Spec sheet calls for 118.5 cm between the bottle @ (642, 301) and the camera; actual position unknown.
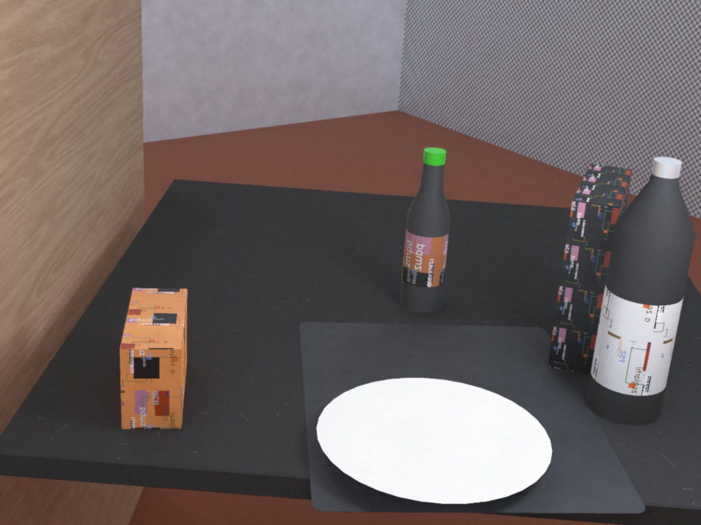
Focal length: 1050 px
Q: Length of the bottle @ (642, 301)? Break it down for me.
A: Distance ≈ 119.0 cm
Endpoints: (617, 422), (669, 157)
Size in pixels = sqrt((669 - 617)^2 + (422 - 157)^2) = 270 px
Physical size = distance * size in pixels / focal length = 119.0 * 270 / 1050 = 30.6 cm
